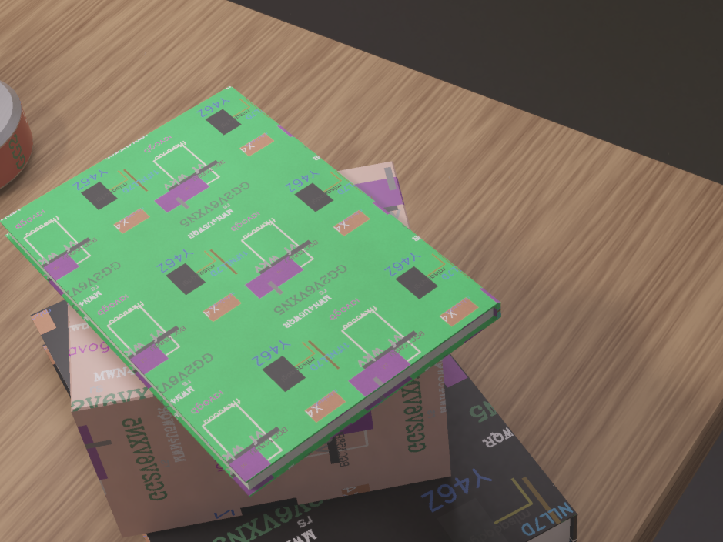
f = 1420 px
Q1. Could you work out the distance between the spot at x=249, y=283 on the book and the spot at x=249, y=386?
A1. 2.1 inches

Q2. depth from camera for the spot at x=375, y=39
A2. 72.9 inches

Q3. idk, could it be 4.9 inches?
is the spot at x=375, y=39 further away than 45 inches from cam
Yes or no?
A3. yes

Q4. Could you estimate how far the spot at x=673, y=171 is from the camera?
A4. 31.6 inches

